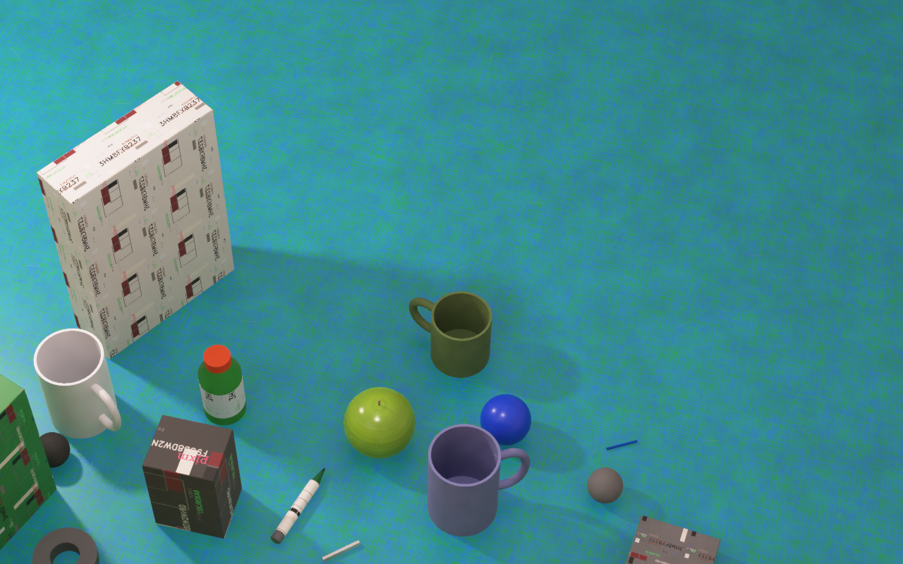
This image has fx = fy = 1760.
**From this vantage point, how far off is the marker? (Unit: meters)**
It's roughly 1.94 m from the lens.

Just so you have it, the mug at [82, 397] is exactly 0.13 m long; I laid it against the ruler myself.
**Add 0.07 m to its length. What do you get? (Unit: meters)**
Going by the figure you gave, it's 0.2 m.

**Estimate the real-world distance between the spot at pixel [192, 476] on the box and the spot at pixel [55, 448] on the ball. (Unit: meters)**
0.21 m

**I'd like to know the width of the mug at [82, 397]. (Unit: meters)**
0.08 m

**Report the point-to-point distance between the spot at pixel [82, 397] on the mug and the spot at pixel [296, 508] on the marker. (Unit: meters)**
I get 0.27 m.

